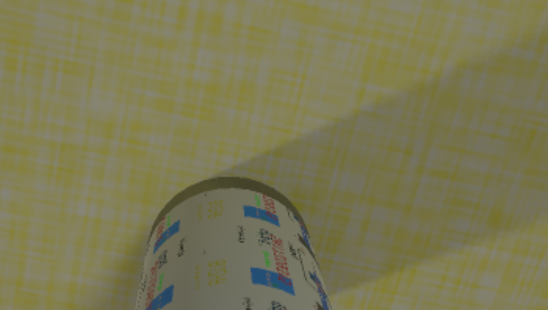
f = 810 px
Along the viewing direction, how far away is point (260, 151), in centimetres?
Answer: About 32.5 cm
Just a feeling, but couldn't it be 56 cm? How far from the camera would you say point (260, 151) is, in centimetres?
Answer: About 32.5 cm
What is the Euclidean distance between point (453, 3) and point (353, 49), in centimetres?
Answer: About 4 cm
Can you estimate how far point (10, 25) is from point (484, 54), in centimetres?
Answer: About 18 cm
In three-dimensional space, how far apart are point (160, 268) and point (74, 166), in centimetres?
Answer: About 7.9 cm
